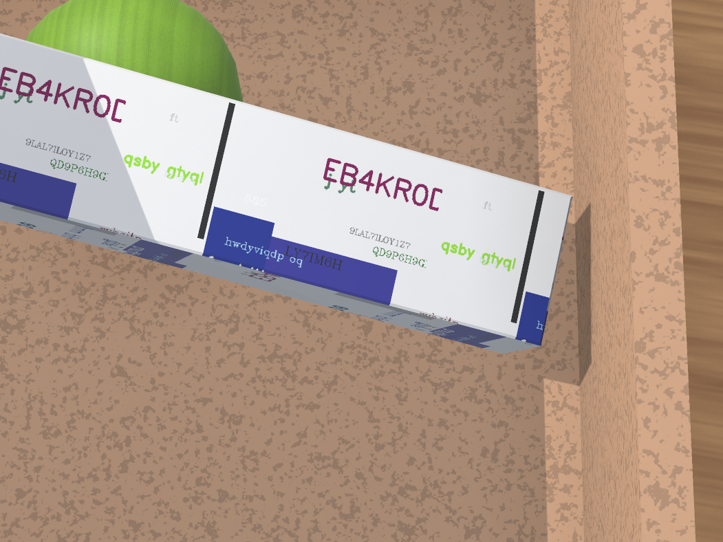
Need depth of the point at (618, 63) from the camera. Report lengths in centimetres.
69.1
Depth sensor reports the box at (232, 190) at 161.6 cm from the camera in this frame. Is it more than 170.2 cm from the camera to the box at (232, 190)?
no
